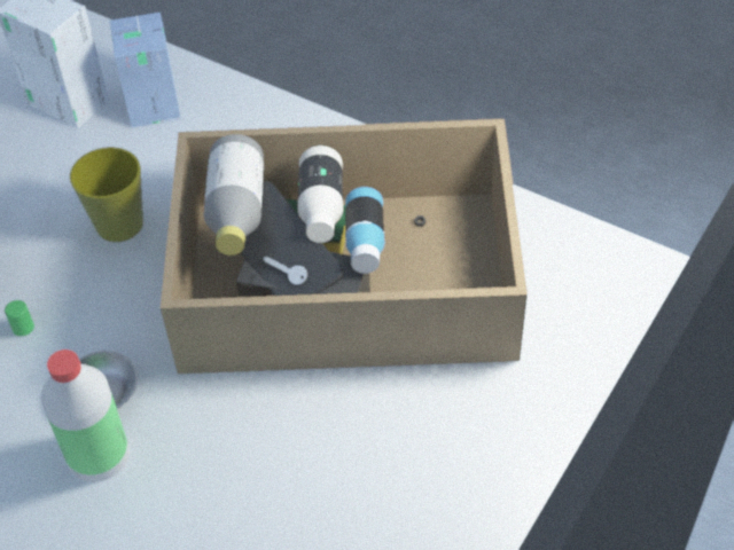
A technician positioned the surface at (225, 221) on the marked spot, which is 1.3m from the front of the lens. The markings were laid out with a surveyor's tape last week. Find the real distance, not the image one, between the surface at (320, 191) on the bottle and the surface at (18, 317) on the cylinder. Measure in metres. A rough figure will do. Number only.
0.4
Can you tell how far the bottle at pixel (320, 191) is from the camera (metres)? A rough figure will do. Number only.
1.3
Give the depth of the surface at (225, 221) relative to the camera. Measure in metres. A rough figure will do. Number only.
1.3
